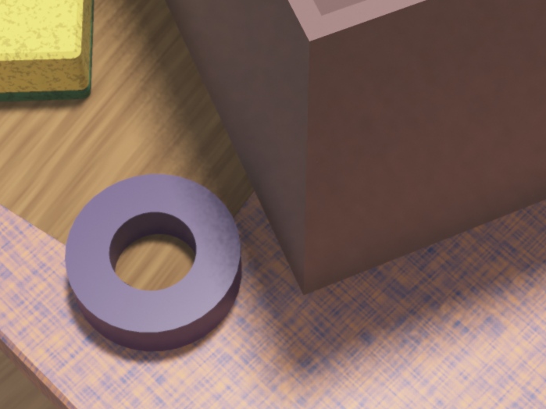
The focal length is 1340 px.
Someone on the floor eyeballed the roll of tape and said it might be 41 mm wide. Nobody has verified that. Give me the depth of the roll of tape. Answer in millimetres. 501
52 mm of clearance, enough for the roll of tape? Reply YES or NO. NO
